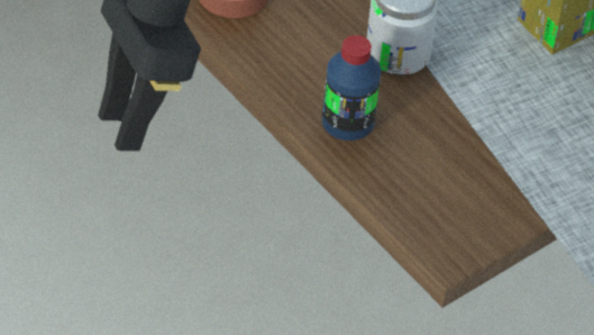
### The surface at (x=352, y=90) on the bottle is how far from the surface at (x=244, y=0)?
0.21 m.

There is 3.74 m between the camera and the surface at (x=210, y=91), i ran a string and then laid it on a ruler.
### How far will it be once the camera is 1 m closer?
2.74 m.

